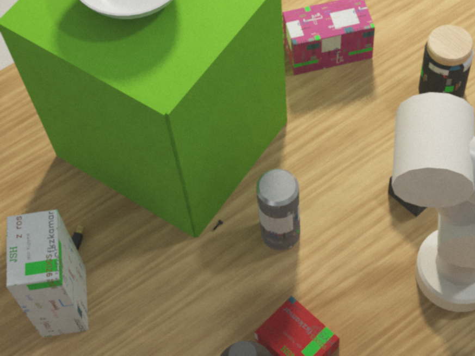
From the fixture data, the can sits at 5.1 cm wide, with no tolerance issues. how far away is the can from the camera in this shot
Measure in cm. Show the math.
Actual span ≈ 5.1 cm, as given
Edge pixels: (258, 210), (299, 208)
Apparent span = √((299 - 258)² + (210 - 208)²) = 41 px
Focal length ≈ 940 px
Distance from the camera = focal length × actual span / apparent span = 940 × 5.1 / 41 = 116.9 cm
